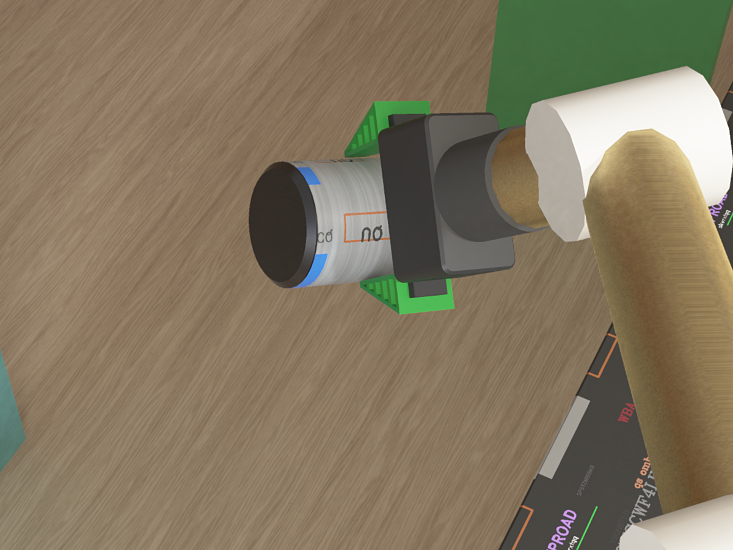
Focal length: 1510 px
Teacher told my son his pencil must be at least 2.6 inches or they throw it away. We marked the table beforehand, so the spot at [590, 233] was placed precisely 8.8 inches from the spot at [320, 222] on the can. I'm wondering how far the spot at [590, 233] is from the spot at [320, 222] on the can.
8.8 inches.
